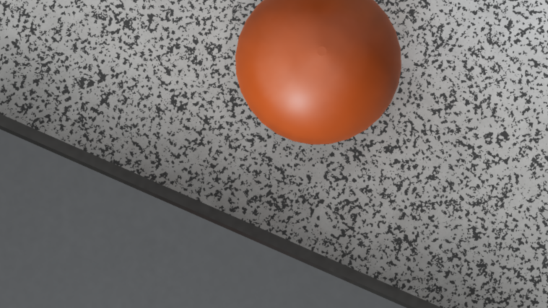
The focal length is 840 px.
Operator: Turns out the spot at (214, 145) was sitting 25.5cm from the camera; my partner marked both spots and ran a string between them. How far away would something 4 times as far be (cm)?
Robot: It works out to 102cm.
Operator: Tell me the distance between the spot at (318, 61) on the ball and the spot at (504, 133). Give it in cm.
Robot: Straight line: 7.6cm.
